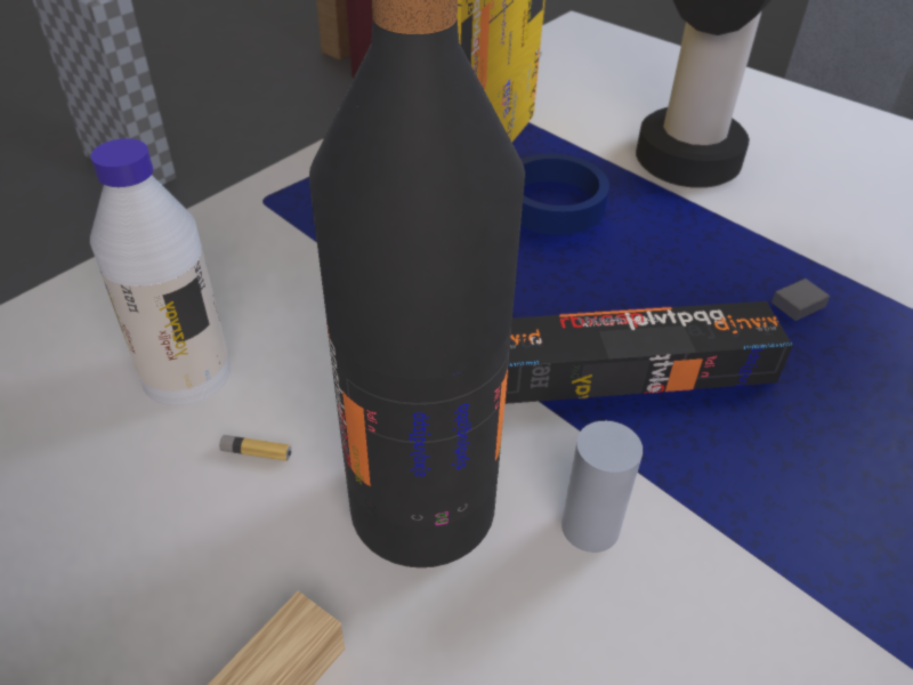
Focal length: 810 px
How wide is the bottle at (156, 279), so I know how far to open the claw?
5.9 cm
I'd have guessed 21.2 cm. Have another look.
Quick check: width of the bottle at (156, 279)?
5.9 cm
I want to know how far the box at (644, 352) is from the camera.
53.5 cm
